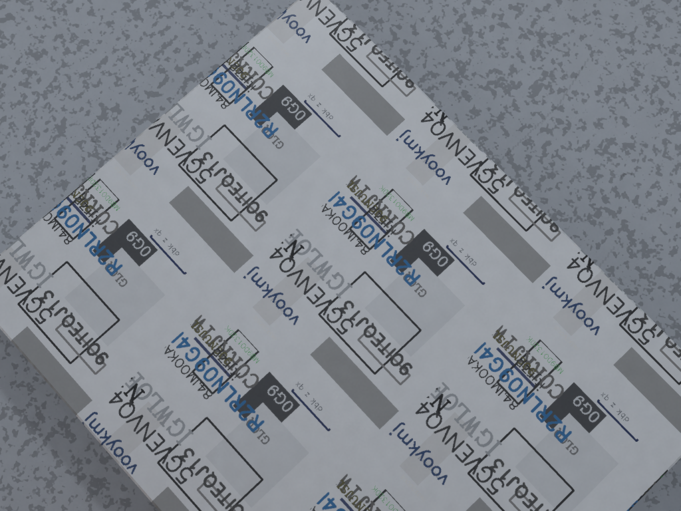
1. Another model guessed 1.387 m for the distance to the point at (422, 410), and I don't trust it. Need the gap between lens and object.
0.35 m
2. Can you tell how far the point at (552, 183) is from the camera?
0.399 m
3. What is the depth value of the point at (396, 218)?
0.365 m
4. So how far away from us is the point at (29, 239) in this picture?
0.362 m
